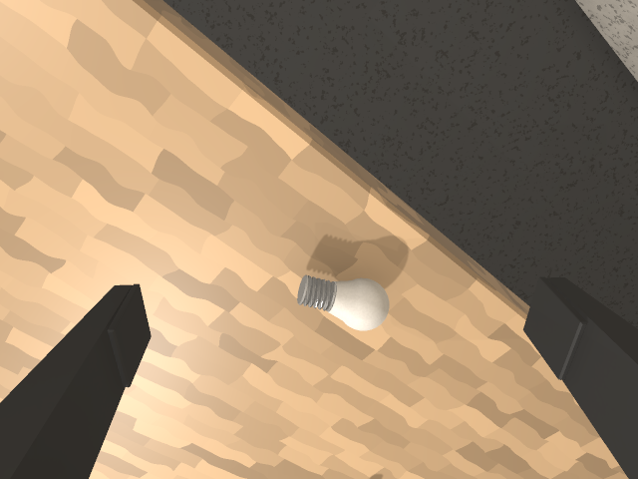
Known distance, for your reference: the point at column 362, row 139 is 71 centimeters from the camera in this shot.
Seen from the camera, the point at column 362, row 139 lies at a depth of 71 centimeters.
